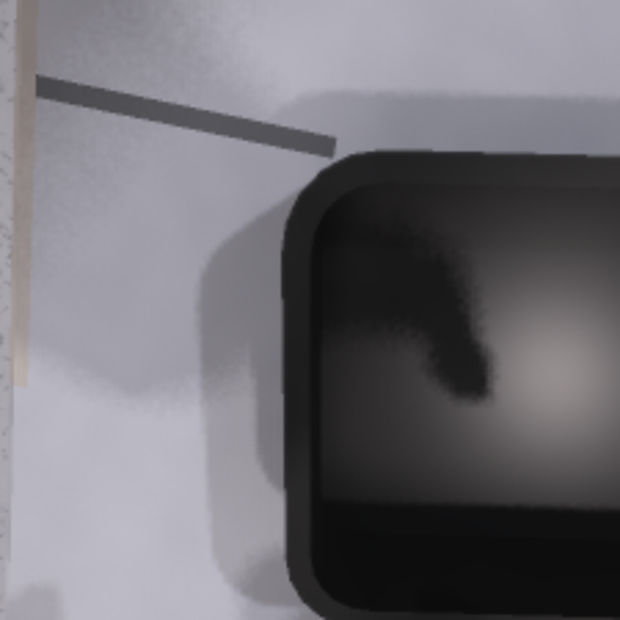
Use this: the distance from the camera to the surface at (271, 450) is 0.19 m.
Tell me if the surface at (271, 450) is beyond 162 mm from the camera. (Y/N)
Y.
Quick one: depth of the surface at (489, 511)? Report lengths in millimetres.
185
